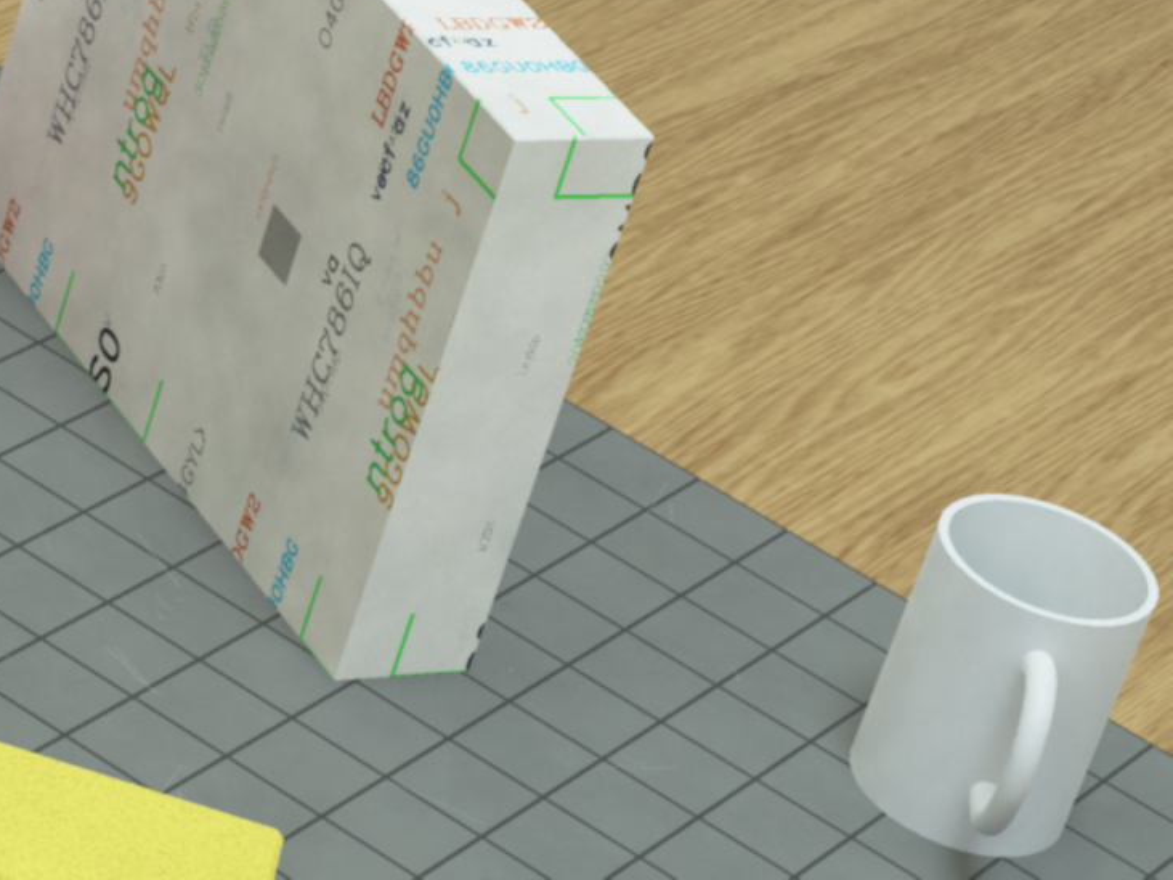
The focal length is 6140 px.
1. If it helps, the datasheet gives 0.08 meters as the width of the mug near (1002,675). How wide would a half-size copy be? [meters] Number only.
0.04
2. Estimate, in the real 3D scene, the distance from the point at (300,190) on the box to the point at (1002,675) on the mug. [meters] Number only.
0.3
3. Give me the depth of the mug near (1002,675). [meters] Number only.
2.16
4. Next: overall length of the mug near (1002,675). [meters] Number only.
0.13
